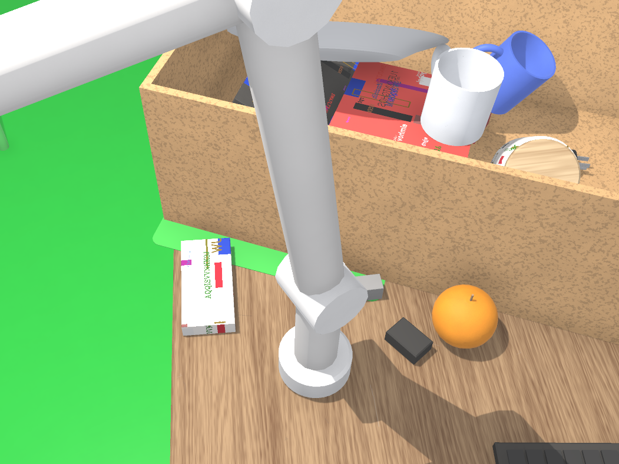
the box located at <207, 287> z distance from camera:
84 cm
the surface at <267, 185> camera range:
82 cm
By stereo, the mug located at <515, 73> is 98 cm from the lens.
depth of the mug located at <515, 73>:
98 cm
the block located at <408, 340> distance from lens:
85 cm
